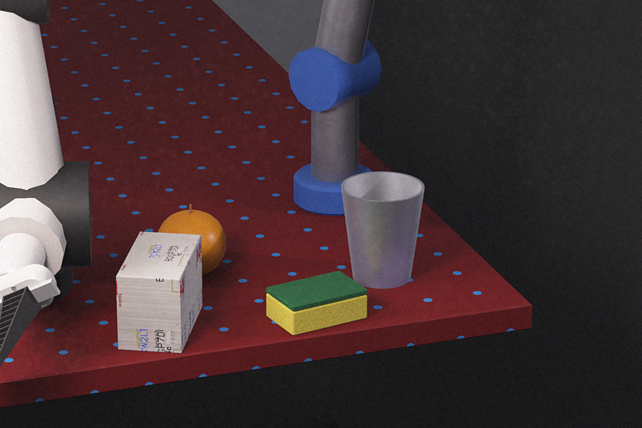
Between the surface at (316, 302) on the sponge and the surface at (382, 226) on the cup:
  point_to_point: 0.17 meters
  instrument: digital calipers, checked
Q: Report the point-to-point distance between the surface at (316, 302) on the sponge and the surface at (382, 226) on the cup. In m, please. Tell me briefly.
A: Straight line: 0.17 meters.
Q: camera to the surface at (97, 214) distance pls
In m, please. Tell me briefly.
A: 3.82 meters.
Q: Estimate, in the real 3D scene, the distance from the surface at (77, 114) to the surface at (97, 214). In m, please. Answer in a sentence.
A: I get 0.45 meters.
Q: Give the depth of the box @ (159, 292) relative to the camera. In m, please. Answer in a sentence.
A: That's 3.34 meters.
